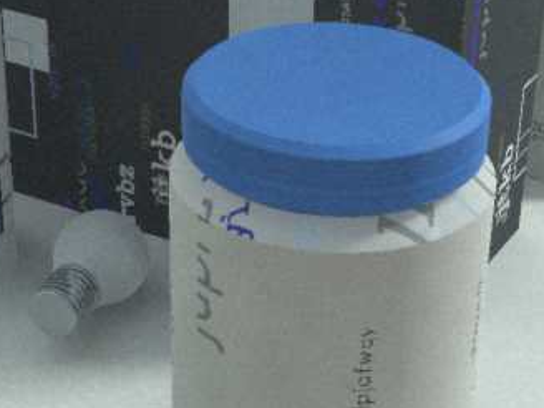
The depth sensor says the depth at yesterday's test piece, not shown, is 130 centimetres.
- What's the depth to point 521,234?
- 46.3 centimetres.
